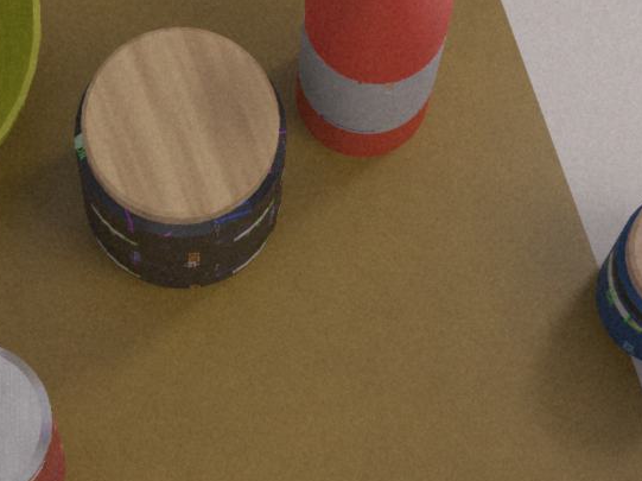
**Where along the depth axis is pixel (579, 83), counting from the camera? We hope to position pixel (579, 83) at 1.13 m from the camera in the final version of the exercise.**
1.315 m

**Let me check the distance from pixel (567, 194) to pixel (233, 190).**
0.197 m

